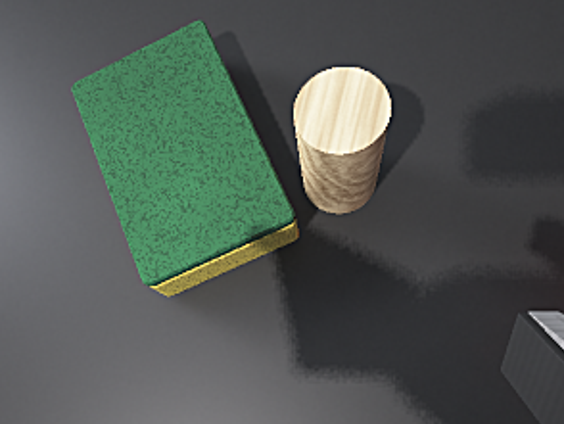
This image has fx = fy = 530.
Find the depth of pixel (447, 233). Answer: About 250 millimeters.
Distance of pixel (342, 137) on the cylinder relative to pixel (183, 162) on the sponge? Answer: About 78 millimeters.
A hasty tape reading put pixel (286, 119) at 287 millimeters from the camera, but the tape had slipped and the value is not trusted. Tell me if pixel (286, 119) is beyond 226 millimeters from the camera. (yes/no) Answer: Yes.
